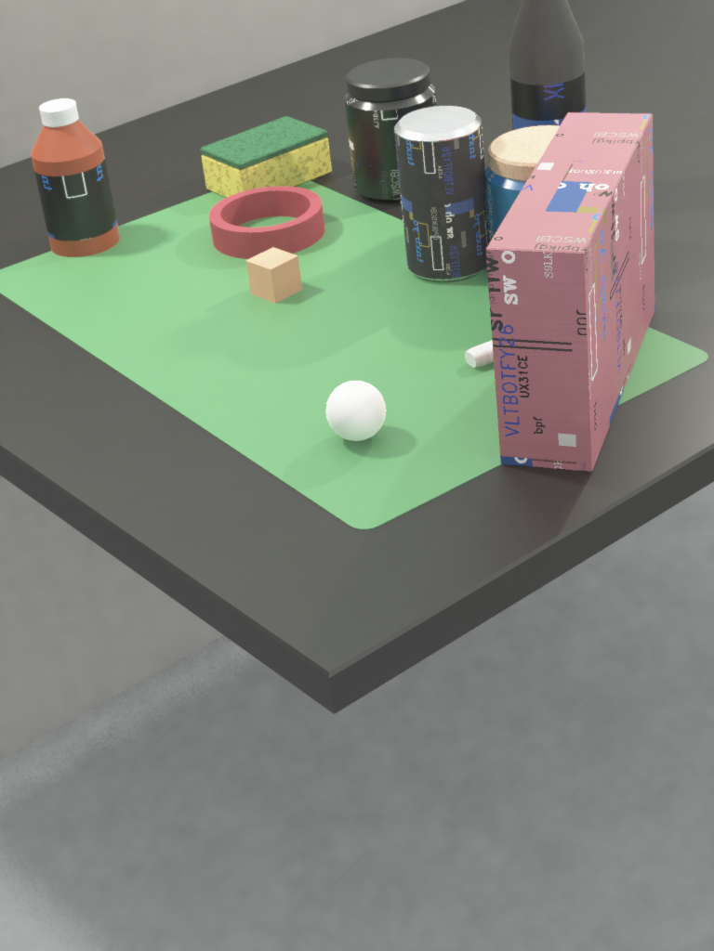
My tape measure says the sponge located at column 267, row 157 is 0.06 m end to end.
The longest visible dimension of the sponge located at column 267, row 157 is 0.06 m.
